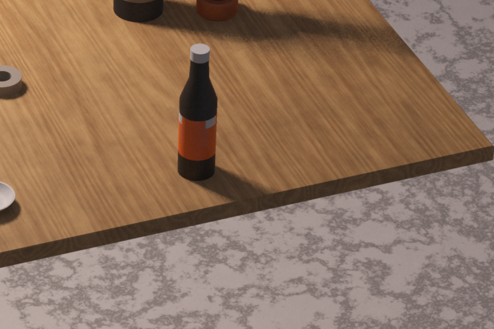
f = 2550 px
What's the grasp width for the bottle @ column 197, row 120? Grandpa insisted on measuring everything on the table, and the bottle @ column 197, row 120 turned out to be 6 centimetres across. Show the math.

True size ~ 6.0 cm (given)
So the width is 6.0 cm.
